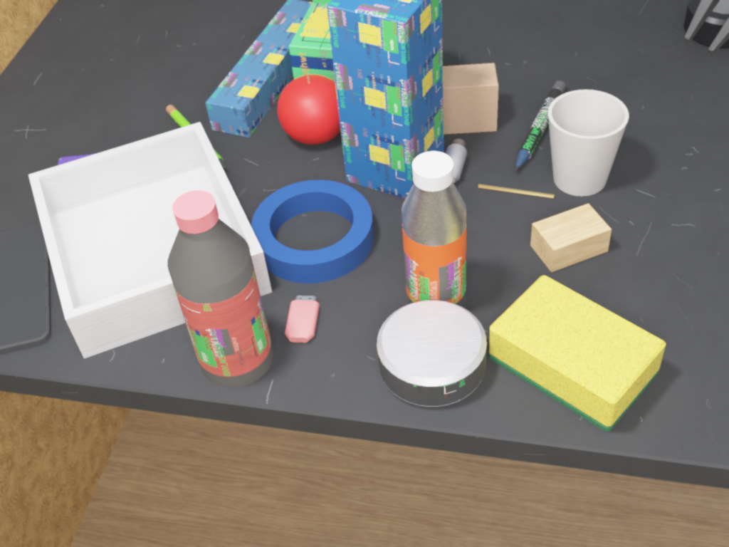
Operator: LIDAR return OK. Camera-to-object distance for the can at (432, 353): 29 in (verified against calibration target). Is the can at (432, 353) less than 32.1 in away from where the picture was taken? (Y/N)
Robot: Y.
